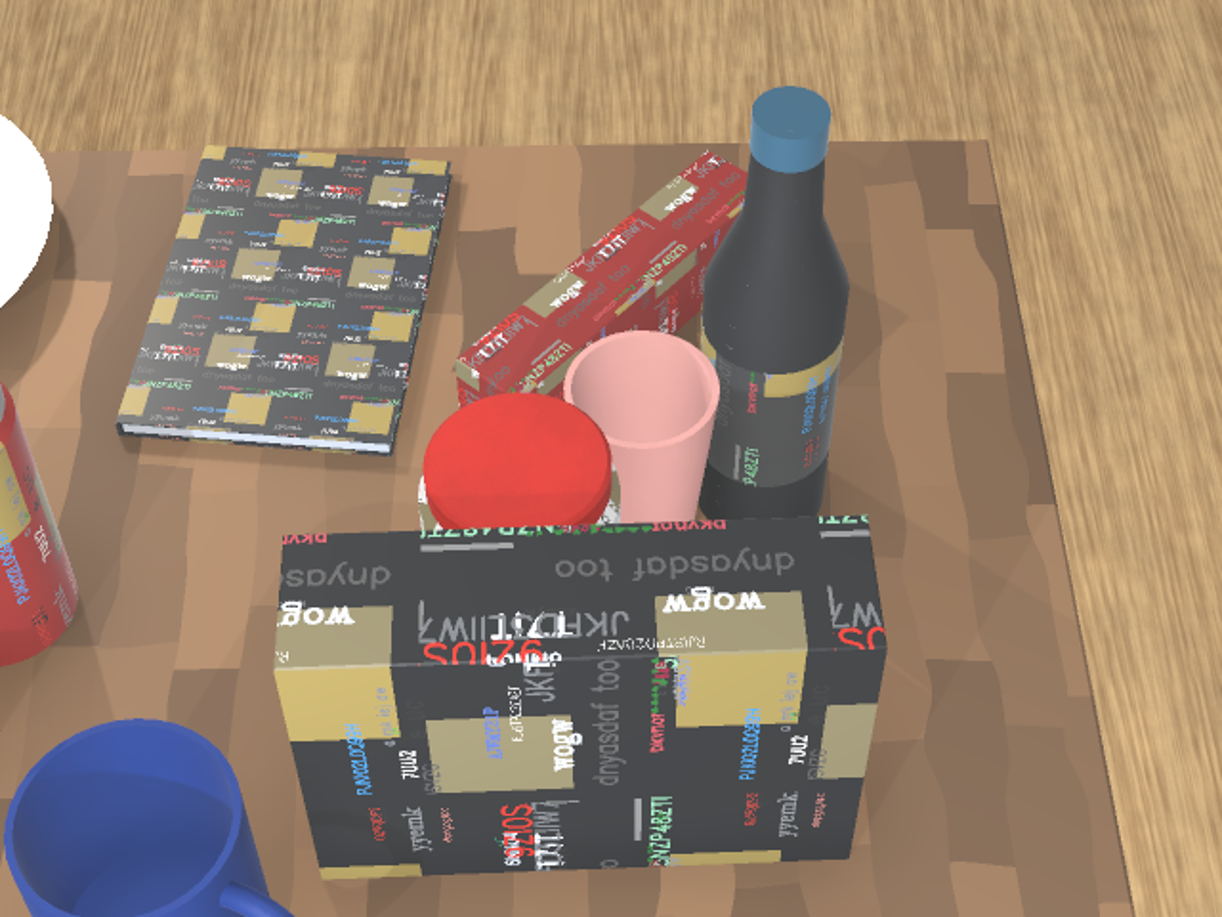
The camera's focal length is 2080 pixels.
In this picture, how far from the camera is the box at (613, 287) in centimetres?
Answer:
~98.1 cm.
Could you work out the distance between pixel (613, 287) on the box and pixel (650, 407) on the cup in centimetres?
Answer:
~8.9 cm.
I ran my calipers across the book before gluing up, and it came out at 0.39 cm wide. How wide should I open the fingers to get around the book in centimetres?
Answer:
That 0.39 cm doesn't fit this picture. I'd estimate 13.4 cm.
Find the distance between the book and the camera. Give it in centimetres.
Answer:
~102.9 cm.
